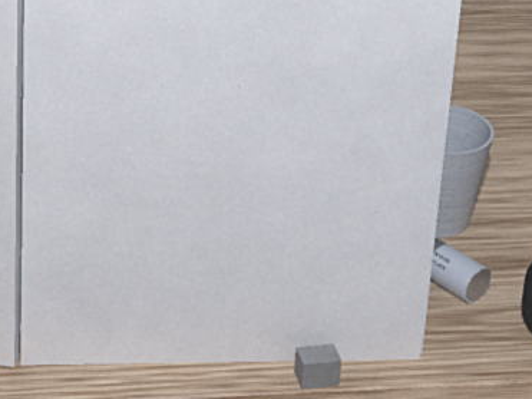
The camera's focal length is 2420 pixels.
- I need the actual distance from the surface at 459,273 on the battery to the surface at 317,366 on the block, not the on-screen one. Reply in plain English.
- Between the surface at 459,273 on the battery and the surface at 317,366 on the block, the distance is 0.18 metres.
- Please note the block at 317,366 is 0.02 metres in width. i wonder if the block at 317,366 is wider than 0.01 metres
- Yes
